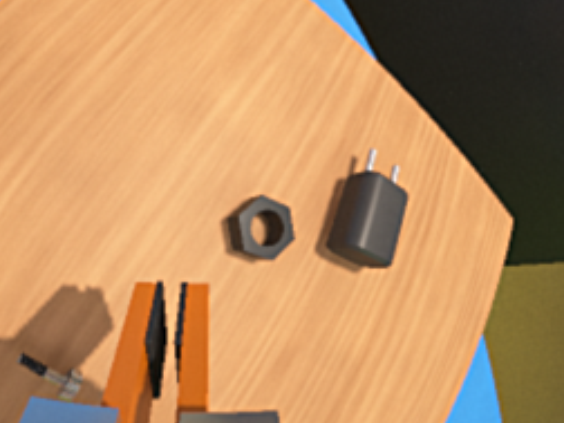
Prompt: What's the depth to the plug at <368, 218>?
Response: It's roughly 19 cm from the lens.

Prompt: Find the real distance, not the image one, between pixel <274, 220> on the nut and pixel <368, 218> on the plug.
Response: Around 4.5 cm.

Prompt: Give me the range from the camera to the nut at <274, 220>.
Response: The depth is 18.5 cm.

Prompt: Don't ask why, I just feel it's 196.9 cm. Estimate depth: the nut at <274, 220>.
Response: The nut at <274, 220> sits about 18.5 cm away.

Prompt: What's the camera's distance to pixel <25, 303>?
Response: Approximately 13.3 cm.

